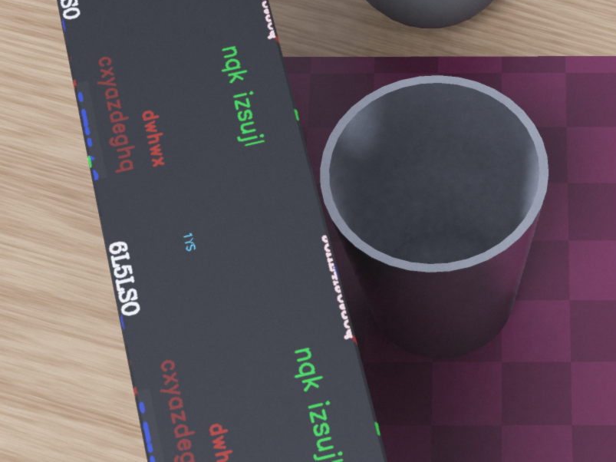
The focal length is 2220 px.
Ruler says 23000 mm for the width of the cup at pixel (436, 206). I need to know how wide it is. It looks closer to 72 mm, so I'd double-check that 23000 mm.
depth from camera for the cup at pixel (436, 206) 806 mm
